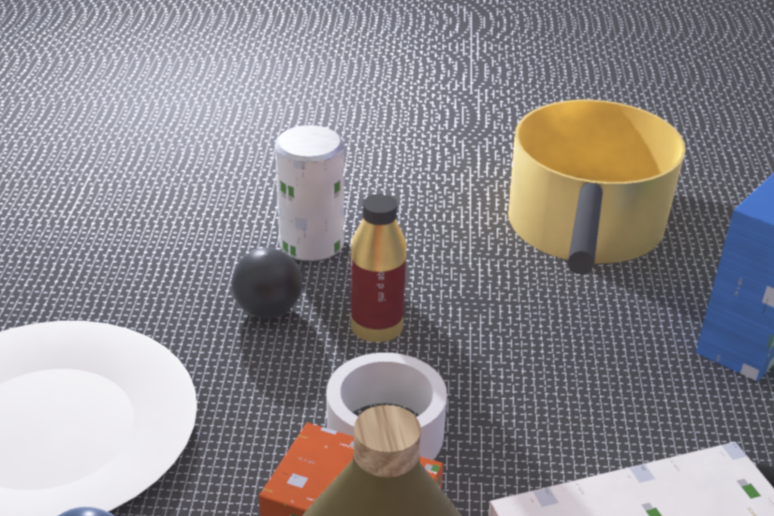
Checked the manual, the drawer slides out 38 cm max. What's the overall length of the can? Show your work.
Depth ~ 110.2 cm
Endpoints: (309, 125), (309, 261)
Size in pixels = 261 - 125 = 136 px
Focal length ~ 1120 px
Real size = depth * size in pixels / focal length = 110.2 * 136 / 1120 = 13.4 cm
